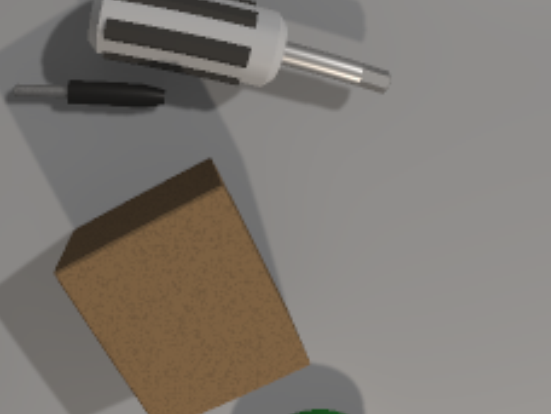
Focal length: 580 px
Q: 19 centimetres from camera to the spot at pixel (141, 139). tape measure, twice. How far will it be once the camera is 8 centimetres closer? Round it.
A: 11 centimetres
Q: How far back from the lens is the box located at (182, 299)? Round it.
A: 16 centimetres
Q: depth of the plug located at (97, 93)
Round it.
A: 18 centimetres
